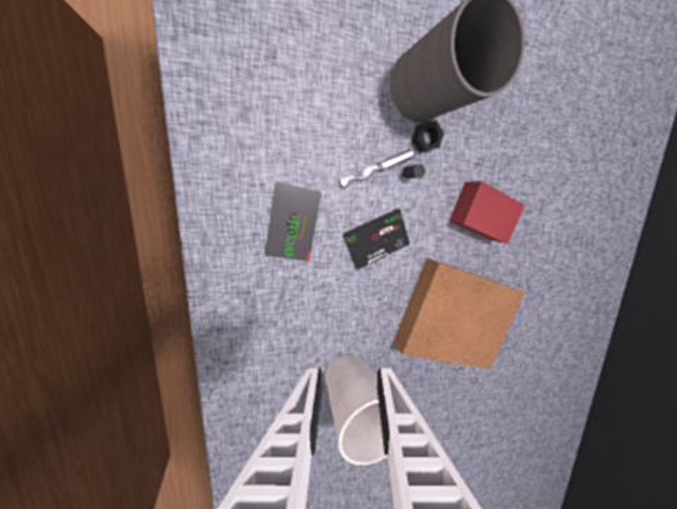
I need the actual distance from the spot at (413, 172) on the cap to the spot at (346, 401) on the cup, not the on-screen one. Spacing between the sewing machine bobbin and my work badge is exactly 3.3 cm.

27.5 cm.

